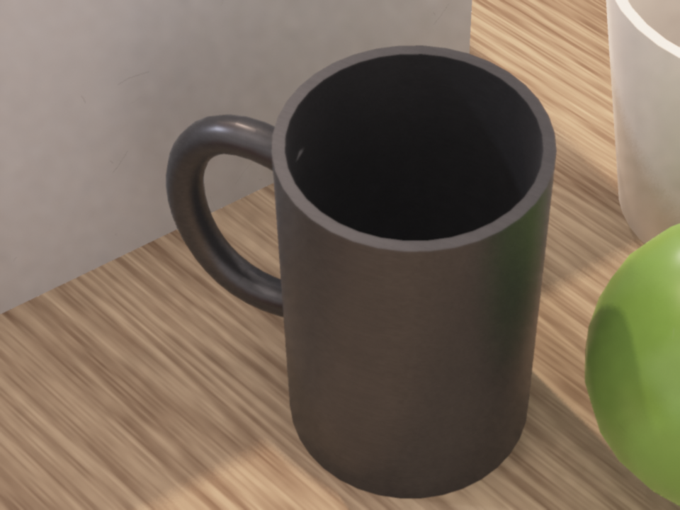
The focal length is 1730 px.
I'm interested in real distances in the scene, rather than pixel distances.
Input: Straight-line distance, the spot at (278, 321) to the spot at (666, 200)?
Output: 4.5 in
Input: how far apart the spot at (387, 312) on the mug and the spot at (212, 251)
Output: 3.2 in
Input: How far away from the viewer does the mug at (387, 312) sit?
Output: 15.5 in
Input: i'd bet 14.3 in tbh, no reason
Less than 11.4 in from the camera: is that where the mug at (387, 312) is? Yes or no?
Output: no
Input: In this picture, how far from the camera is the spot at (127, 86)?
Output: 18.2 in
